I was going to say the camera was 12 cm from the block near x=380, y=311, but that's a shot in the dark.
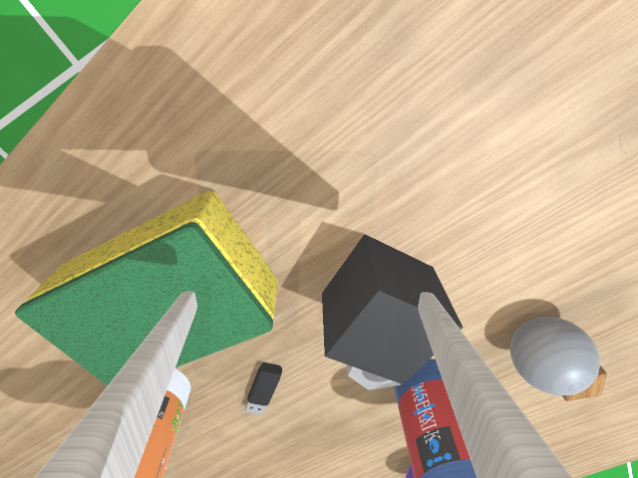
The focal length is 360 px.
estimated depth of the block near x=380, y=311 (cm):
14.2
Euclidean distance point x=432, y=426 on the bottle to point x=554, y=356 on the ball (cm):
7.1
